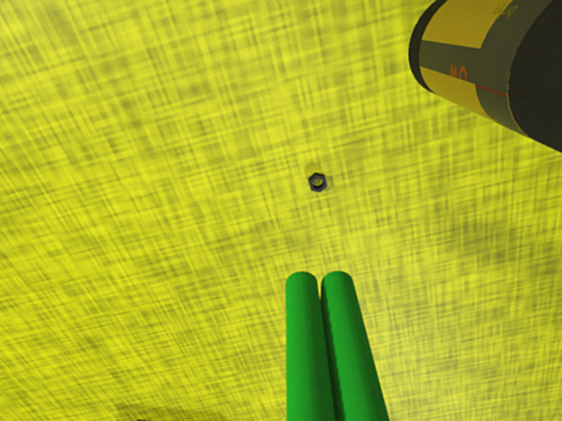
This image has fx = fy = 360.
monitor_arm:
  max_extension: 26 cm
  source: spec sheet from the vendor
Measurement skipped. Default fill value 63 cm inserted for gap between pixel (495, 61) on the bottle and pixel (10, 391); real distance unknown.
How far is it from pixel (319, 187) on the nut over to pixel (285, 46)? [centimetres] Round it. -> 8 cm
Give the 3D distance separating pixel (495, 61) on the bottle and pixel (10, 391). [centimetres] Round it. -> 38 cm
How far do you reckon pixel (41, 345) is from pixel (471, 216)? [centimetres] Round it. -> 31 cm
